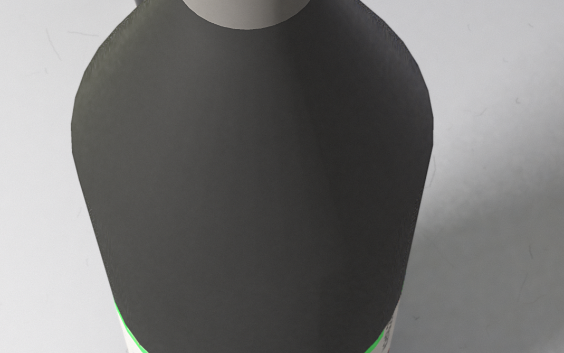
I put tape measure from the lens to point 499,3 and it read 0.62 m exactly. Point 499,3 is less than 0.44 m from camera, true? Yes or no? no
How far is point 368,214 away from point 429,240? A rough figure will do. around 0.27 m
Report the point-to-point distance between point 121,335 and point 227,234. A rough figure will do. around 0.26 m
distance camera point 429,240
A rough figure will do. around 0.56 m
